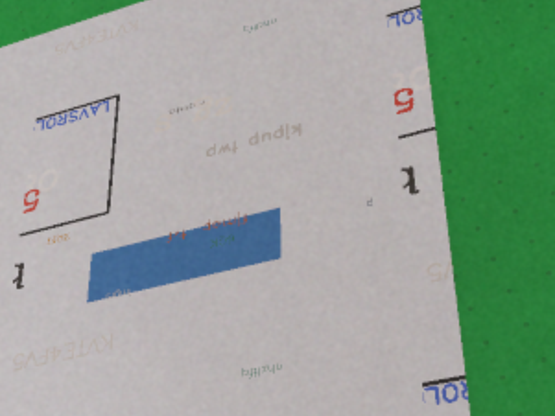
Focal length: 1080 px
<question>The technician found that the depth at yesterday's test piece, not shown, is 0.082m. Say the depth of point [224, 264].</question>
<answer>about 0.246m</answer>
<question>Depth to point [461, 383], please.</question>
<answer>about 0.208m</answer>
